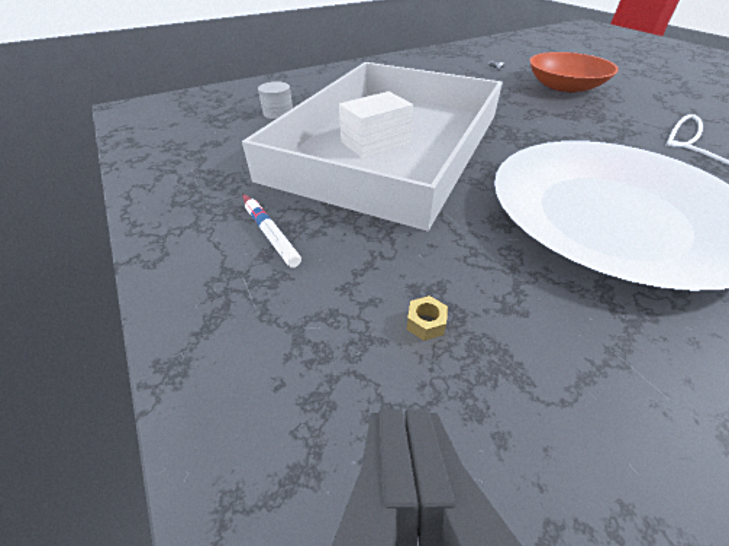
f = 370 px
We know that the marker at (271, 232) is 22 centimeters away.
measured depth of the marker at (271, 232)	22 centimeters
